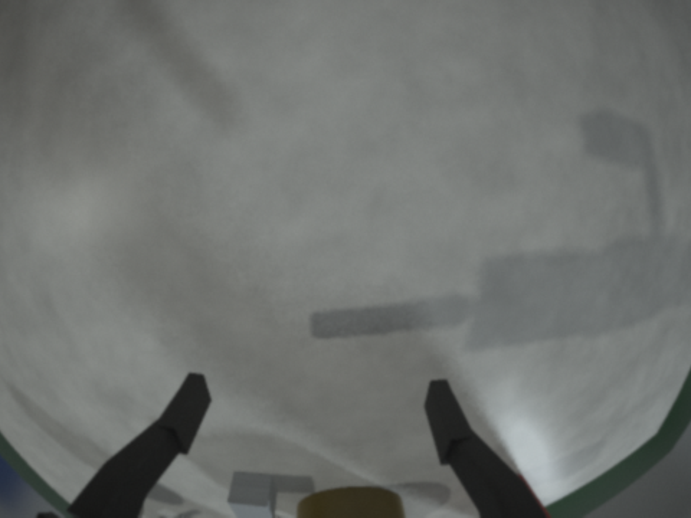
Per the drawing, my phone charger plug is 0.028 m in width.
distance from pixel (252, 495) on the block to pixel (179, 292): 0.183 m.
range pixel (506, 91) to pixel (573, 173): 0.068 m.
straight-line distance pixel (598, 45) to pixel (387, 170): 0.179 m.
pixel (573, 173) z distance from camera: 0.151 m.
